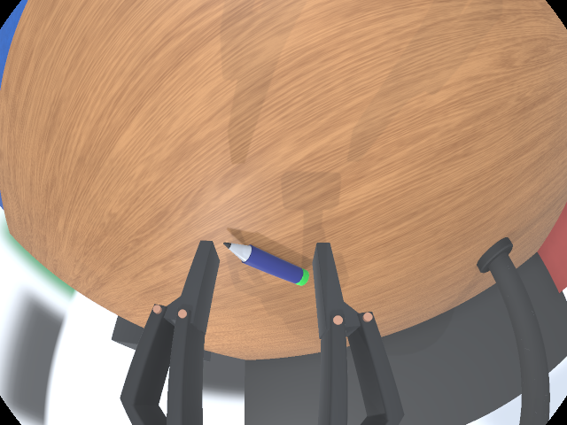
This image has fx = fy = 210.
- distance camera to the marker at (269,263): 19.4 cm
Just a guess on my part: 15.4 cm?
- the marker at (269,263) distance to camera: 19.4 cm
